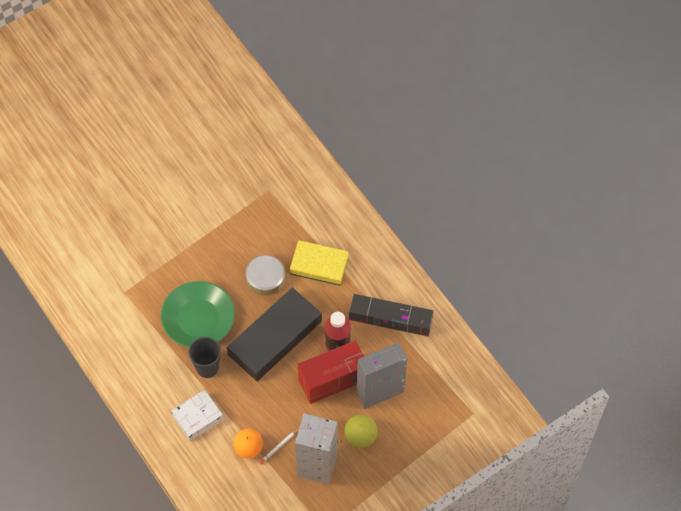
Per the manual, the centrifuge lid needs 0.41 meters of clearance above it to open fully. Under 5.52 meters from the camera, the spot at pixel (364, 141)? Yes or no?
yes

